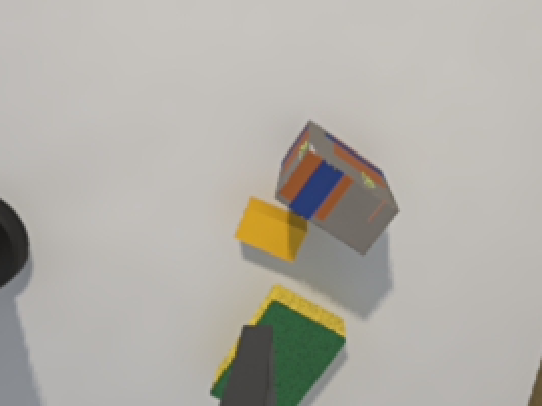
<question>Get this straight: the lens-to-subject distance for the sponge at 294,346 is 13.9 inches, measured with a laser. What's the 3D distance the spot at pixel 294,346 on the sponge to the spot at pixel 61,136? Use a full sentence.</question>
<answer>A string stretched from the spot at pixel 294,346 on the sponge to the spot at pixel 61,136 would measure 8 inches.</answer>
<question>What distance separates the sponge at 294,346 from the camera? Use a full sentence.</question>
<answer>In camera coordinates, the sponge at 294,346 has a depth of 13.9 inches.</answer>
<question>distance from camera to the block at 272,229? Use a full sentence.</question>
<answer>Measured from the camera, the block at 272,229 is 13.1 inches away.</answer>
